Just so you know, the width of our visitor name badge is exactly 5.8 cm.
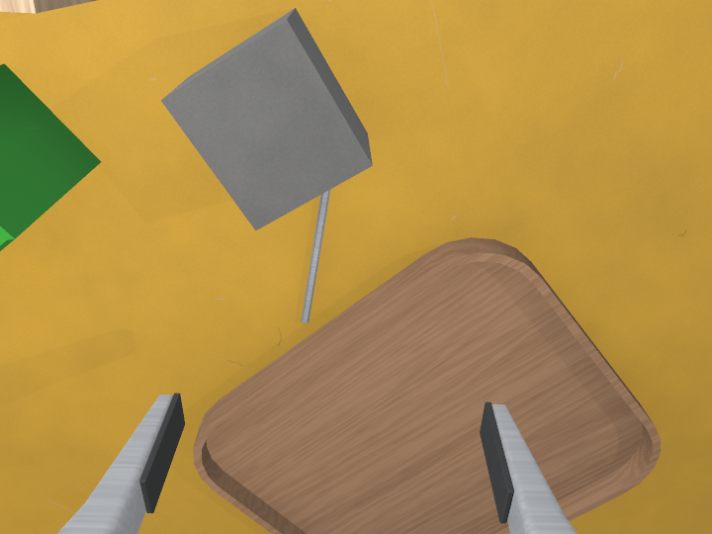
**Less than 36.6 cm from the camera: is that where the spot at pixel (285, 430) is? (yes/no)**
Yes

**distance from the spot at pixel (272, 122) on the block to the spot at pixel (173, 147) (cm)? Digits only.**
6

